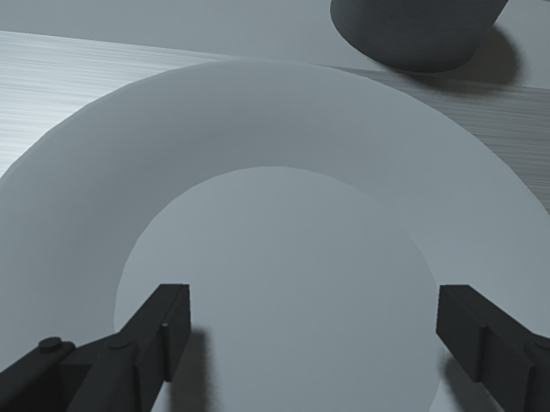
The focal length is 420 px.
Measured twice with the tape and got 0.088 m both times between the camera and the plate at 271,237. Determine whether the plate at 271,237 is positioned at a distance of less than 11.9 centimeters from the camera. Yes
